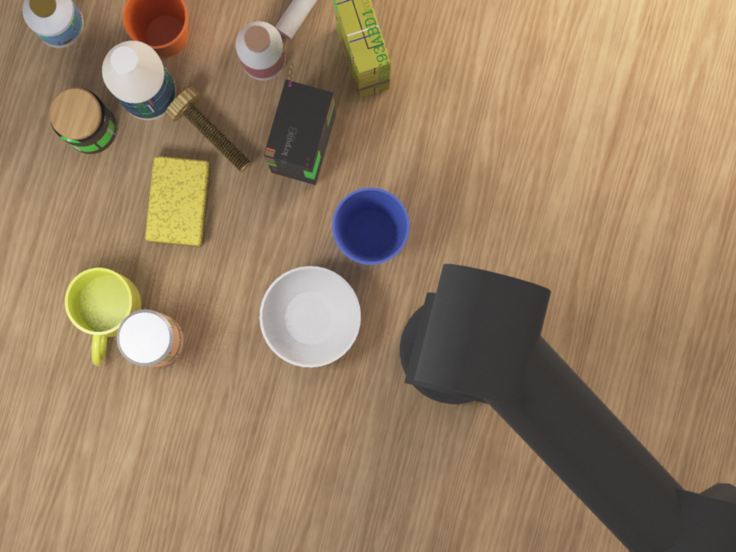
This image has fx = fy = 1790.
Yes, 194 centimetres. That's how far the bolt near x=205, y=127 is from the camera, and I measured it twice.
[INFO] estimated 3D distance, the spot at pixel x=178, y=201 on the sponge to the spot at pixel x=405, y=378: 31 centimetres
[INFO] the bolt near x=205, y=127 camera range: 194 centimetres
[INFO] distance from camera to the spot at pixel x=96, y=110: 185 centimetres
